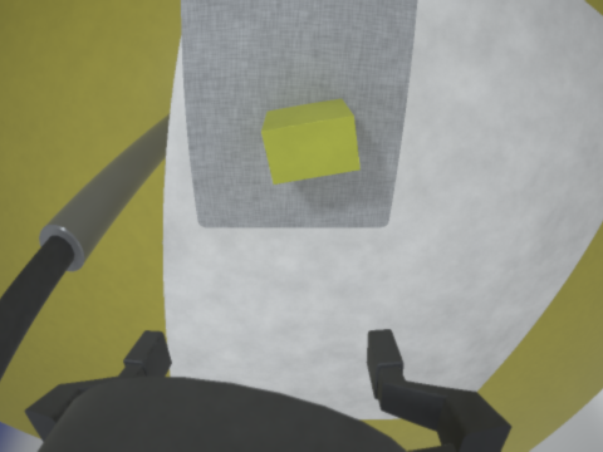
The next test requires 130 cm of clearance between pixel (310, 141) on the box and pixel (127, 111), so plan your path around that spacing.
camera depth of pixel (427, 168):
43 cm
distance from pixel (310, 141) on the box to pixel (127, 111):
117 cm
